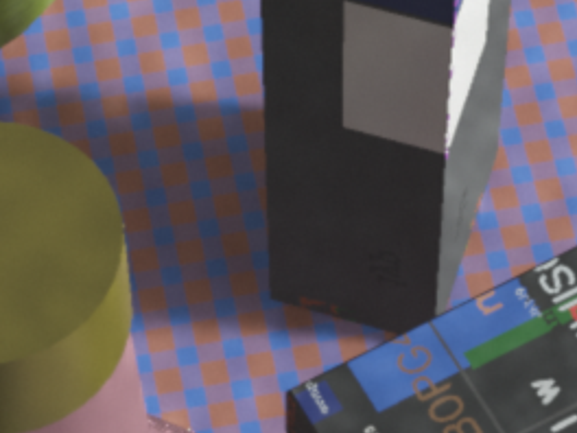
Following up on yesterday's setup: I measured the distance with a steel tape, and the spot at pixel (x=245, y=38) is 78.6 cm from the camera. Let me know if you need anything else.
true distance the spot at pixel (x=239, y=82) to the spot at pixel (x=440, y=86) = 14.3 cm
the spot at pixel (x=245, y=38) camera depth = 78.6 cm
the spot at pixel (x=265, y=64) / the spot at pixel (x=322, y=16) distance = 2.7 cm
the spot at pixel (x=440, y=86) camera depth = 64.3 cm
